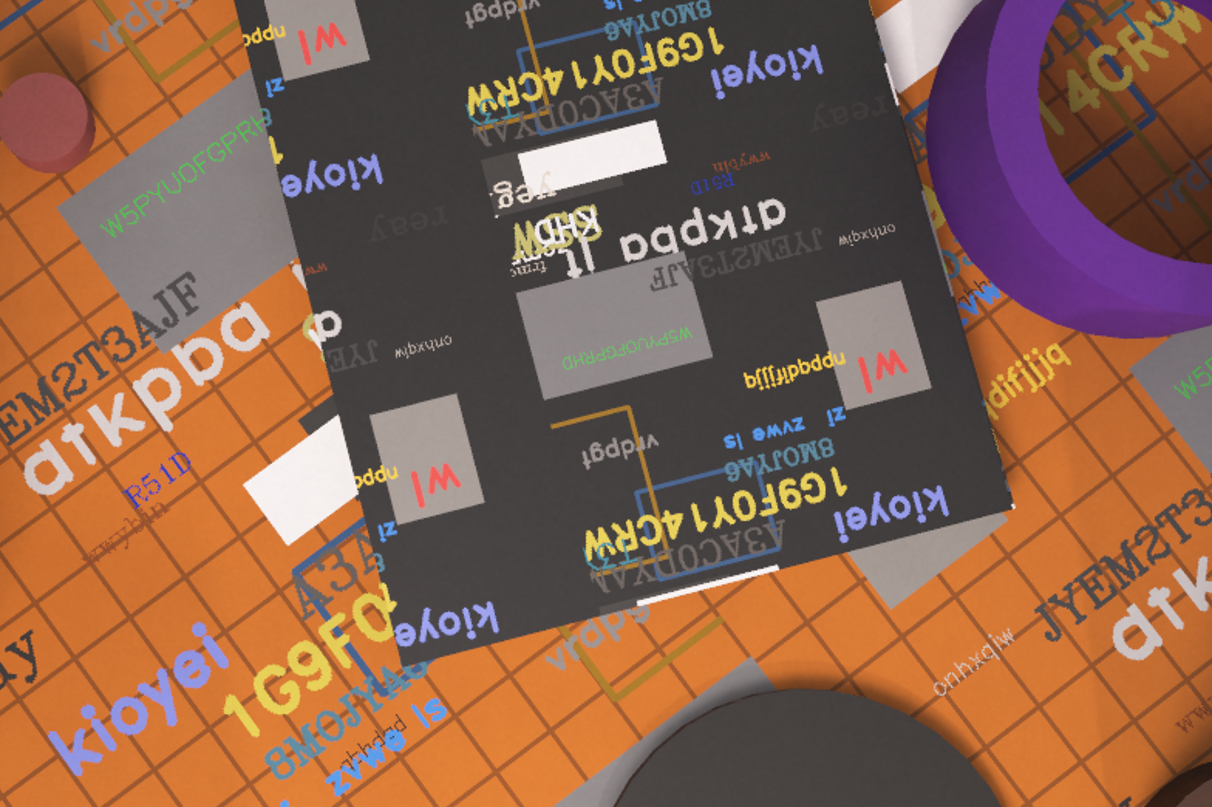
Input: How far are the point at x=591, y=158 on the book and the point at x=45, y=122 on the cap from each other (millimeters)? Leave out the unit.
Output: 131
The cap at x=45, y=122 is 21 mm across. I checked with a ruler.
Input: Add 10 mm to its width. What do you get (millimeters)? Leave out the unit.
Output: 31
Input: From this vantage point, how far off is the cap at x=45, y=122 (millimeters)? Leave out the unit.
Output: 463
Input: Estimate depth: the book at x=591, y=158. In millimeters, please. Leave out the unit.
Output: 467
